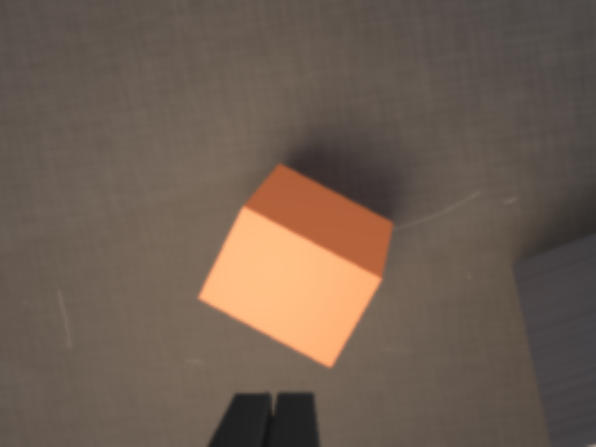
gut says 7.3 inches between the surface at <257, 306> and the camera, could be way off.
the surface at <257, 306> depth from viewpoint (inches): 7.2
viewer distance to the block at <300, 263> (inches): 7
